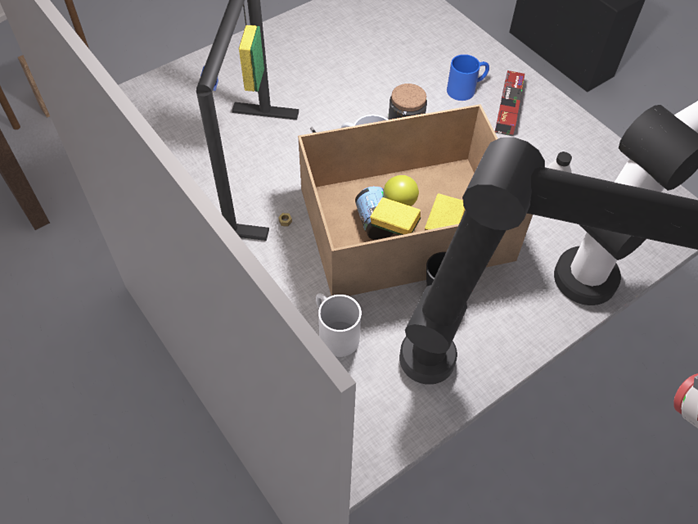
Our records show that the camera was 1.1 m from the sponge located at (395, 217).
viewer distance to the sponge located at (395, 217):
1.1 m
